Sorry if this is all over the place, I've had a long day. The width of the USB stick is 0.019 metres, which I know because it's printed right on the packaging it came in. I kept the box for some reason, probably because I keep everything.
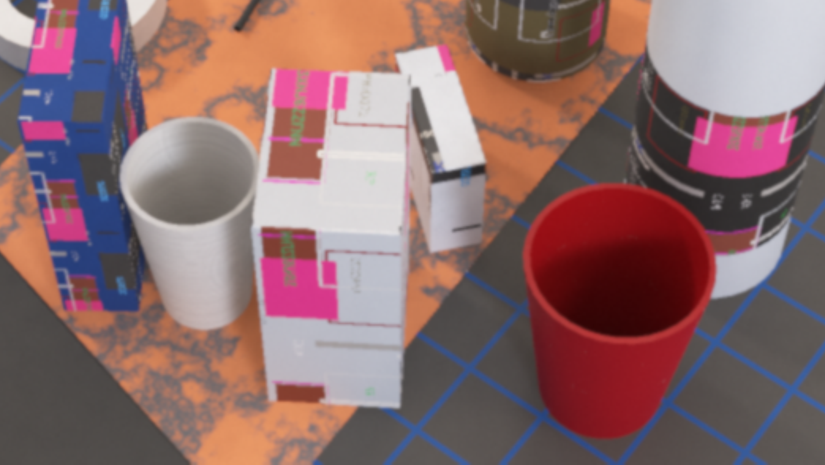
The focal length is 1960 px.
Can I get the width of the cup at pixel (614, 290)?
The cup at pixel (614, 290): about 0.084 metres.
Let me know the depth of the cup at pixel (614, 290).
I'd say 0.988 metres.
